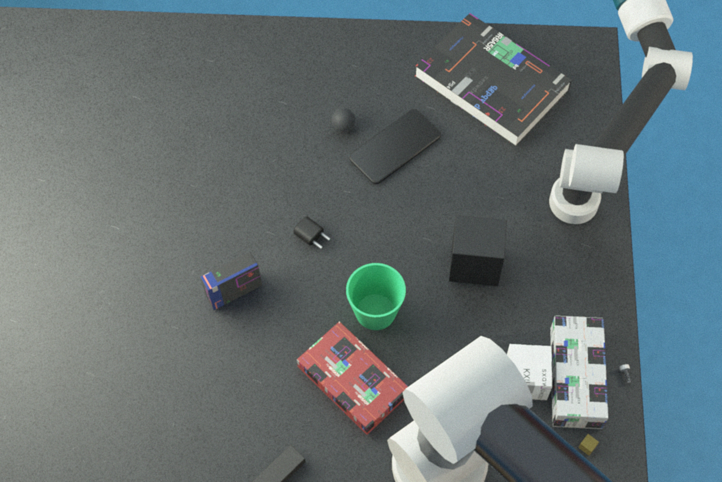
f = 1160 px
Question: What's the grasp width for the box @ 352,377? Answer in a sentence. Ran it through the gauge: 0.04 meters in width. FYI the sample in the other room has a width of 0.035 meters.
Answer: You said it's 0.04 meters.

